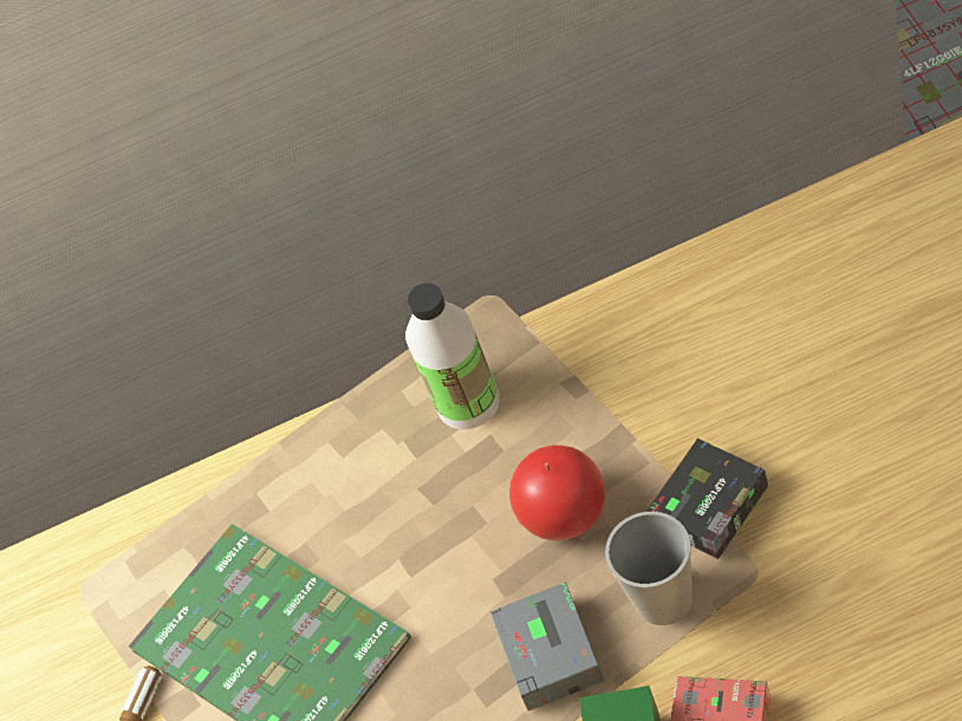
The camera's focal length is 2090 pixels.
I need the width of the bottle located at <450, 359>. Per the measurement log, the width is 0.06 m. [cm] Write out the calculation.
Real size = 6.0 cm (from the question)
Answer: 6.0 cm
